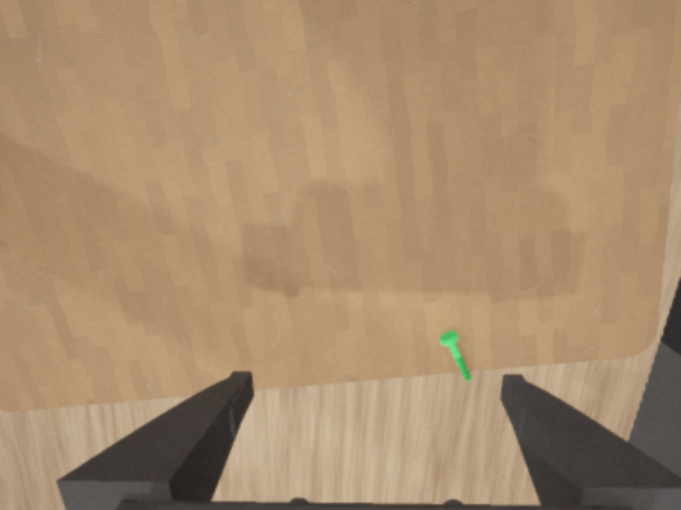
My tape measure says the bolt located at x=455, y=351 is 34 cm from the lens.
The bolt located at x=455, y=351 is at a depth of 34 cm.
